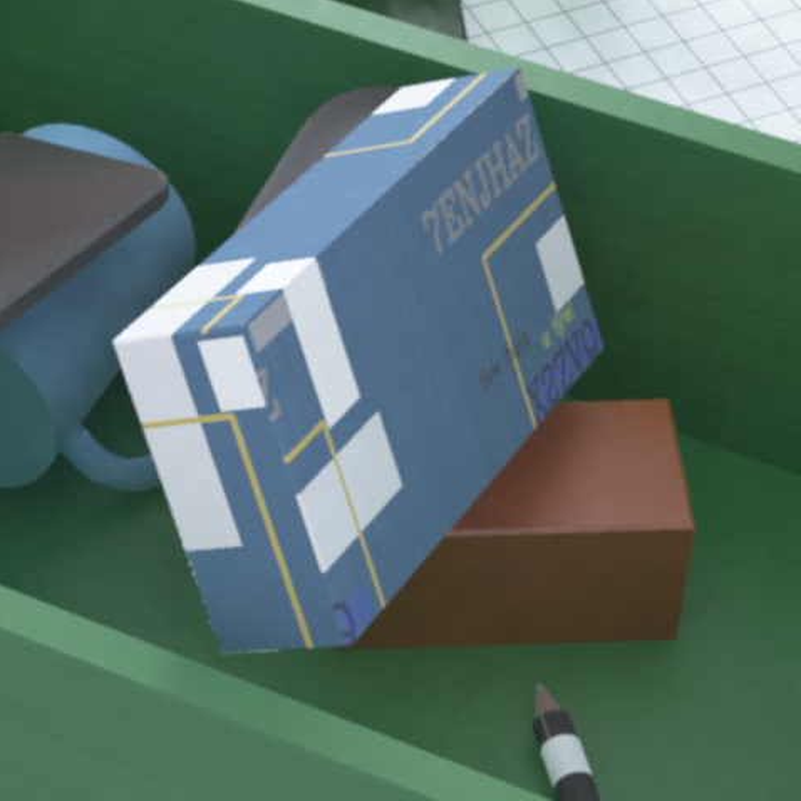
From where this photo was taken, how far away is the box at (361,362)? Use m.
0.793 metres.

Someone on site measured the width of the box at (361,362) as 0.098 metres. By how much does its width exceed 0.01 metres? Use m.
0.088 metres.

